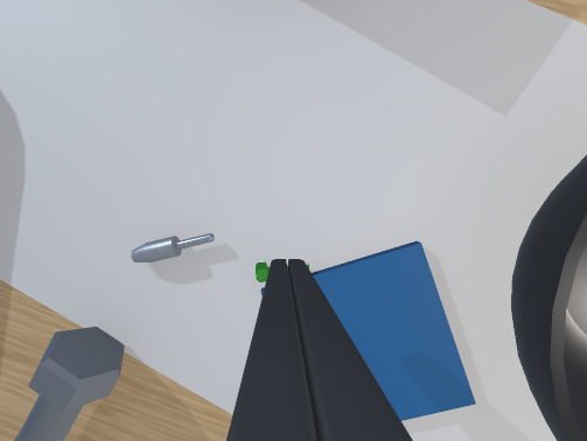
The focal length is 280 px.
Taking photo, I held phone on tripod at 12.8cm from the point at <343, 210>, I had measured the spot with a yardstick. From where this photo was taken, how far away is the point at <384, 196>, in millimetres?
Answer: 128 mm
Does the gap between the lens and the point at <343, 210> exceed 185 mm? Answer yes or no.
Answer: no
